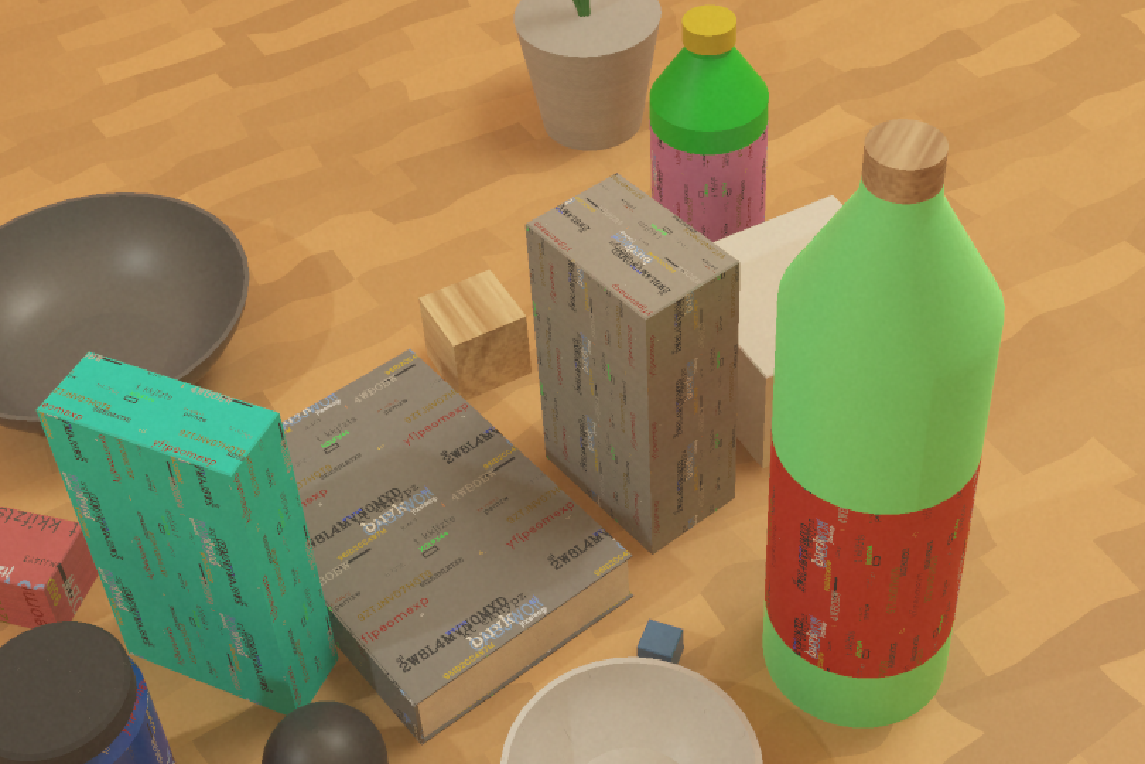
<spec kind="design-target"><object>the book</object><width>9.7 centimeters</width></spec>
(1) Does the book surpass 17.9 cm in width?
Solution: no
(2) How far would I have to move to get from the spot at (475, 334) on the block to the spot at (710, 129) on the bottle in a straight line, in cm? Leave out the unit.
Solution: 17.3
